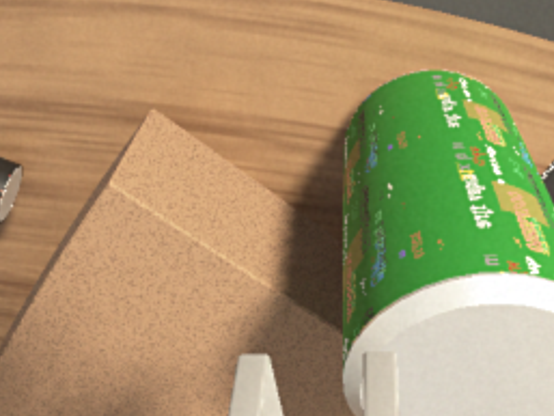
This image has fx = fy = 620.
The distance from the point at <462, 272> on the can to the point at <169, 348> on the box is 14.1 centimeters.
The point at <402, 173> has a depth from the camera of 16.5 centimeters.
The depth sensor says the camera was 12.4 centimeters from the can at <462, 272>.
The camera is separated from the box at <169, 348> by 23.4 centimeters.
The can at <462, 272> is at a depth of 12.4 centimeters.
